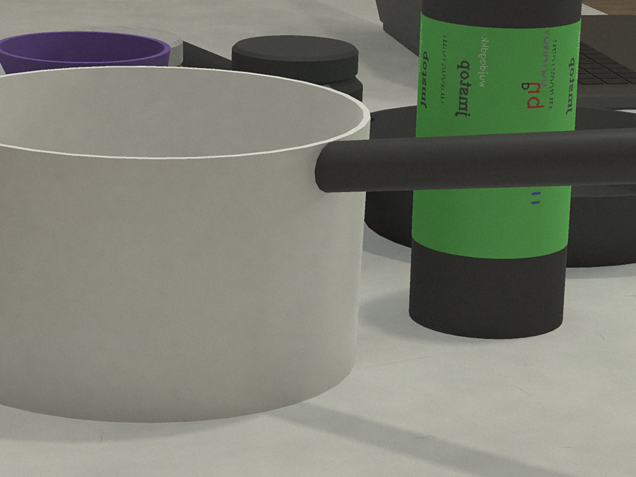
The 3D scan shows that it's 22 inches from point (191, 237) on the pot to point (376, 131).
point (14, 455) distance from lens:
46.5 inches.
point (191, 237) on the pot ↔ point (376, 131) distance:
22 inches.
